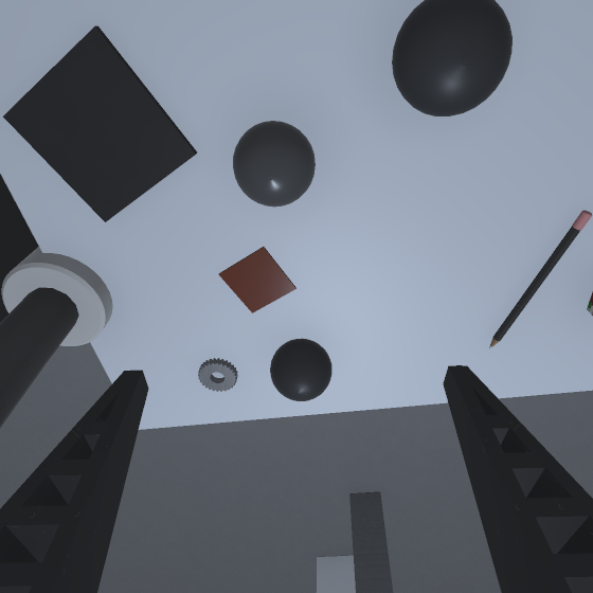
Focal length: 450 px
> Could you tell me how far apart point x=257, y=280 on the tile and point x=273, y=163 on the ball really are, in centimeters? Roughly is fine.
~13 cm
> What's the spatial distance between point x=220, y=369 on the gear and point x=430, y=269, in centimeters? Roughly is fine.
About 22 cm, straight-line.
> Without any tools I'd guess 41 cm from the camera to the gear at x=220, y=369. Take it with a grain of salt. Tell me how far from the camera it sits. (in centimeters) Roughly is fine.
It's about 44 cm away.
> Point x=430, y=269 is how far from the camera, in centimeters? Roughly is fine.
38 cm or so.
